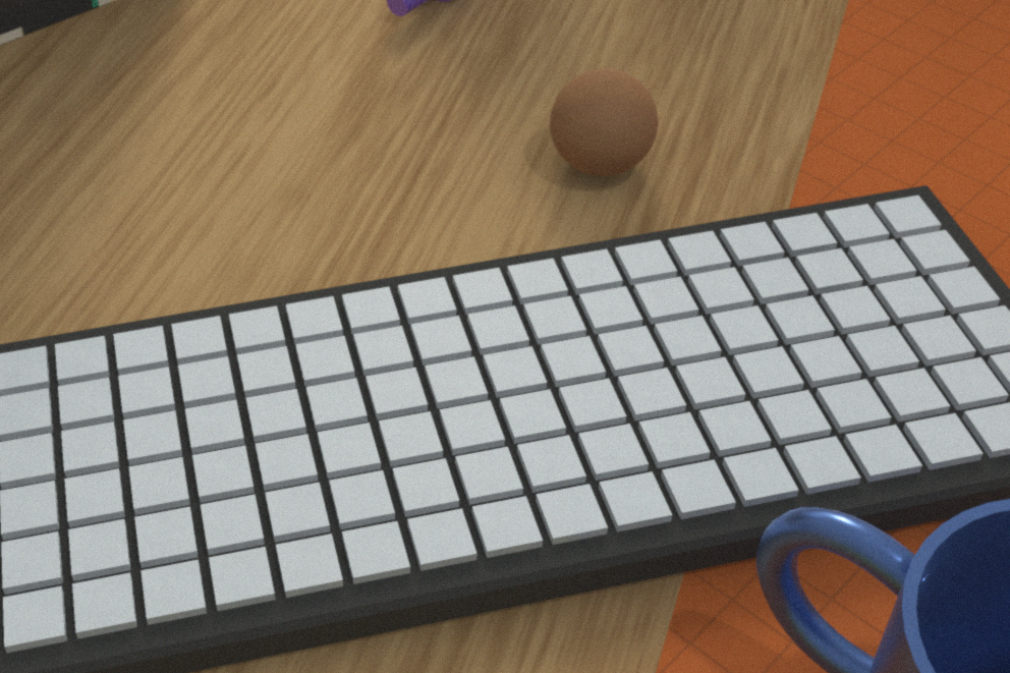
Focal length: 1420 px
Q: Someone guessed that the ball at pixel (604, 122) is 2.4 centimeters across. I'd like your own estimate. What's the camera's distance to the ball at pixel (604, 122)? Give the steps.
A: True span ≈ 3.9 cm
Edge pixels: (565, 160), (641, 84)
Span in pixels = √((641 − 565)² + (160 − 84)²) = 107 px
Distance from the camera = focal length × true span ÷ span in pixels = 1420 × 3.9 ÷ 107 = 51.8 cm
